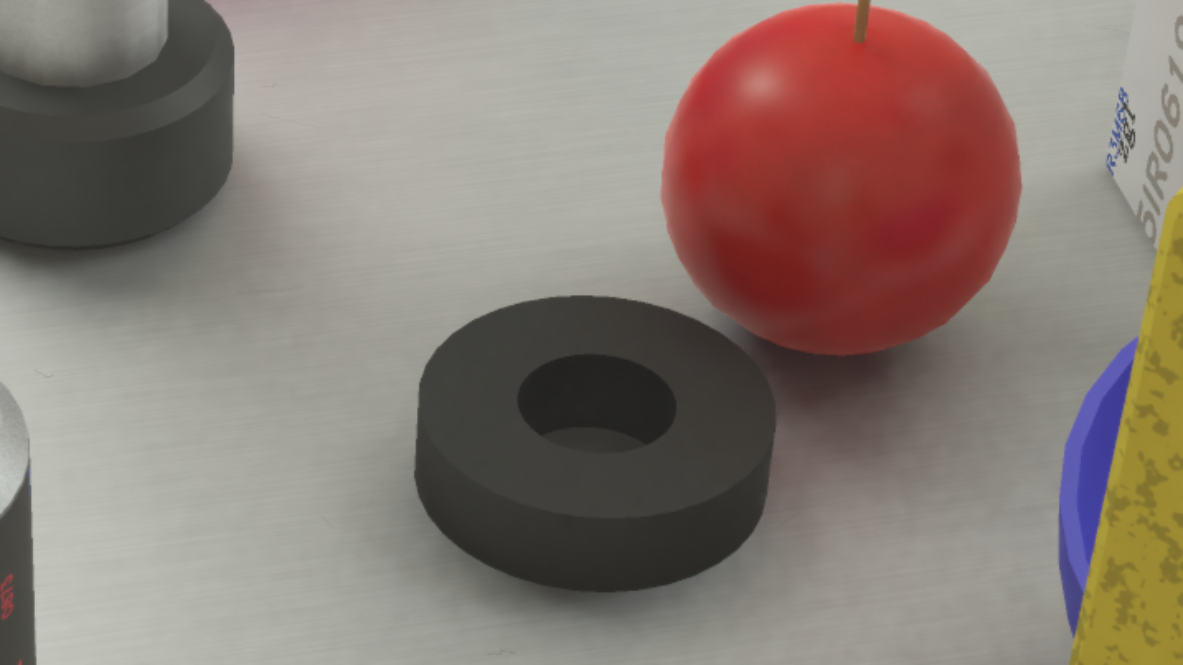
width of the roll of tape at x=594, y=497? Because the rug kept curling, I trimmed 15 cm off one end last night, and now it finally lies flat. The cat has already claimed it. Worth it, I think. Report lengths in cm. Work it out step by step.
Depth ≈ 77.1 cm
Edge pixels: (419, 427), (770, 459)
Span in pixels = √((770 − 419)² + (459 − 427)²) = 352 px
Focal length ≈ 3900 px
Physical span = depth × span in pixels / focal length = 77.1 × 352 / 3900 = 7.0 cm
